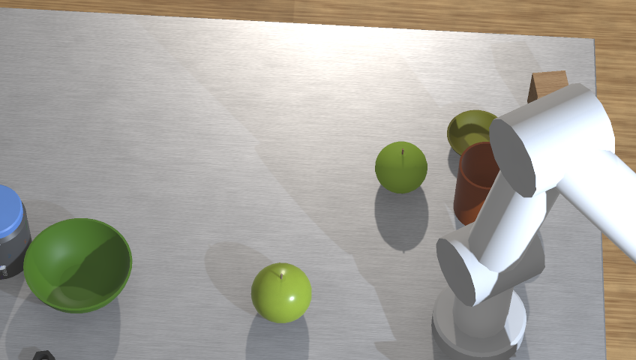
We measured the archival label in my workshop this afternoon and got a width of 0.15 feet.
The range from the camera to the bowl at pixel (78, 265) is 8.2 feet.
